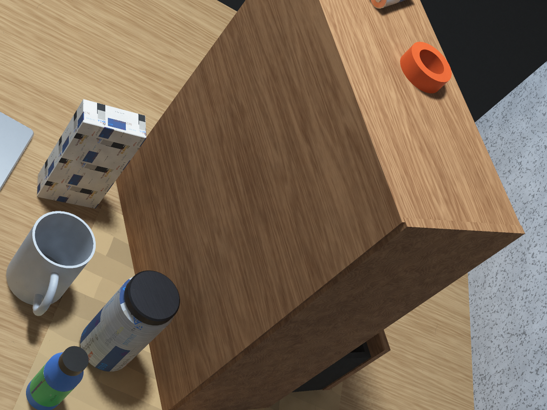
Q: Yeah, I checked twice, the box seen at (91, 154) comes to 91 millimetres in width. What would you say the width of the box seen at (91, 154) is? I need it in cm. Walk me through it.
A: Real size = 9.1 cm (your figure)
No estimate is needed, so the answer is 9.1 cm.
